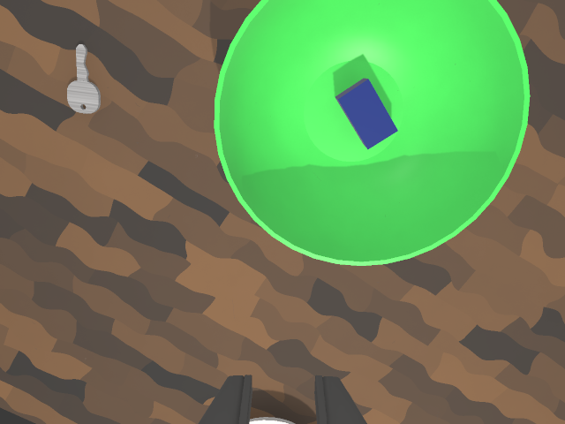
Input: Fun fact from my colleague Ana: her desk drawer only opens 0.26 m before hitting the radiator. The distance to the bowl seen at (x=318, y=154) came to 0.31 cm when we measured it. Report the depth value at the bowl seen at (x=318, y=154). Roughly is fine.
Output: It looks closer to 0.31 m, so I'd double-check that 0.31 cm.
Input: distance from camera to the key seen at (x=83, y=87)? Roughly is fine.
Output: 0.3 m.
